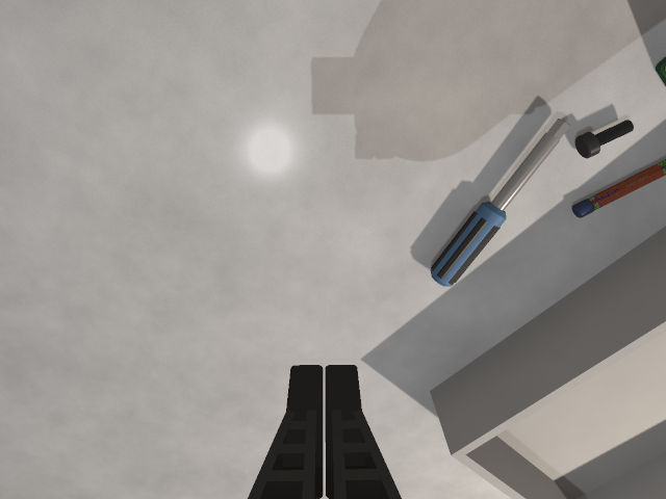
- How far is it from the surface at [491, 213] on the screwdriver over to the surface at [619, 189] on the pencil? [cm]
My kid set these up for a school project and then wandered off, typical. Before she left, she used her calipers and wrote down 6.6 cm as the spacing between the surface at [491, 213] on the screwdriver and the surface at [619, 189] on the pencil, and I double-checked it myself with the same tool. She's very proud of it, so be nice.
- Going straight from the surface at [491, 213] on the screwdriver to the surface at [619, 189] on the pencil covers 6.6 cm.
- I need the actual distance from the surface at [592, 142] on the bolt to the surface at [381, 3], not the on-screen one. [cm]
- A string stretched from the surface at [592, 142] on the bolt to the surface at [381, 3] would measure 11.3 cm.
